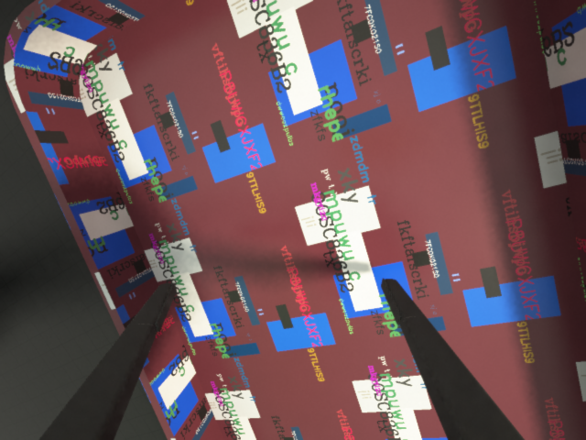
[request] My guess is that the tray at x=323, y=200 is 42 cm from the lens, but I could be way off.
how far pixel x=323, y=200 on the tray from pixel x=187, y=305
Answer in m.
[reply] 0.092
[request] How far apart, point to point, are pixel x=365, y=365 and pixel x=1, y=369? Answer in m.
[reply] 0.265
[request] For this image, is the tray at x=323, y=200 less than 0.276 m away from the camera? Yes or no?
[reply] yes
